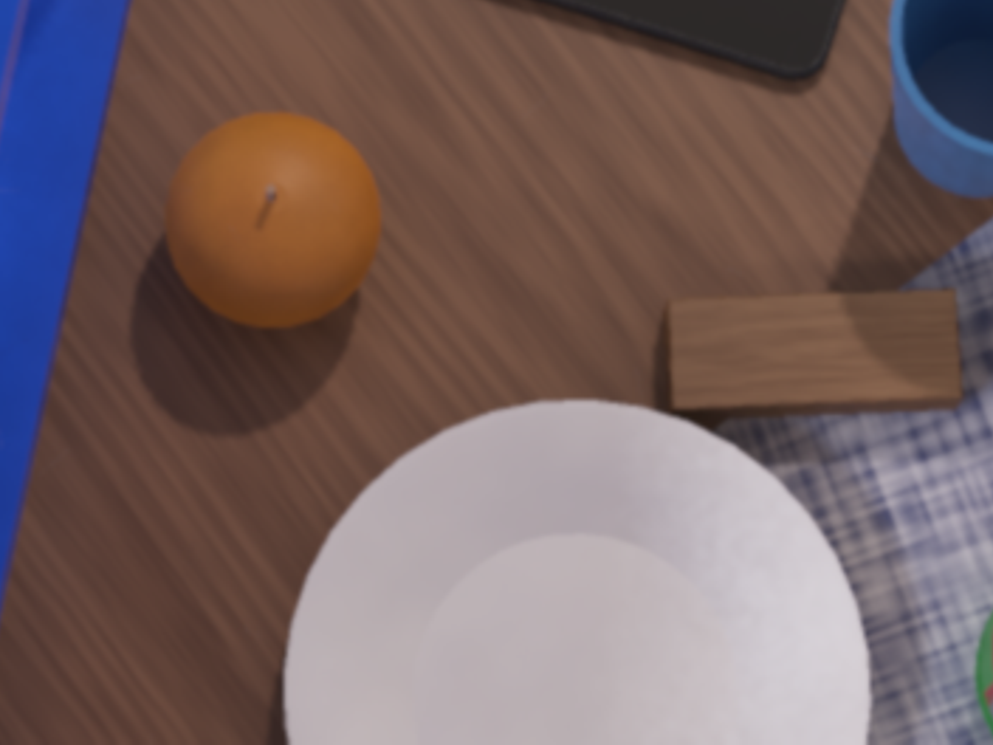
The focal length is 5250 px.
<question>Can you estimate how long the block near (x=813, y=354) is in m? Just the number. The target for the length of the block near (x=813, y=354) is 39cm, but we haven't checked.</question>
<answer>0.08</answer>
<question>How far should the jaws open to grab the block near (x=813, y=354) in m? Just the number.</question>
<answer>0.03</answer>
